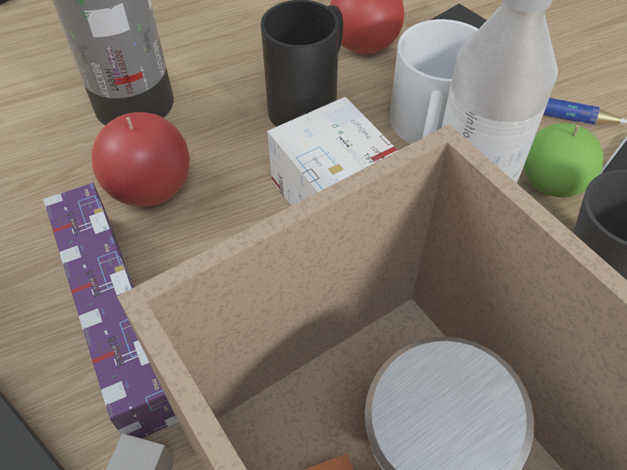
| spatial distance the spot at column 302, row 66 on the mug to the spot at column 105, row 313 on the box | 25 centimetres |
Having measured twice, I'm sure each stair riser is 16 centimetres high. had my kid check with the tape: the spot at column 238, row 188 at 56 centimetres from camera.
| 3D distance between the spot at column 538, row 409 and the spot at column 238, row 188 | 30 centimetres |
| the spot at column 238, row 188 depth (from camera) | 56 centimetres |
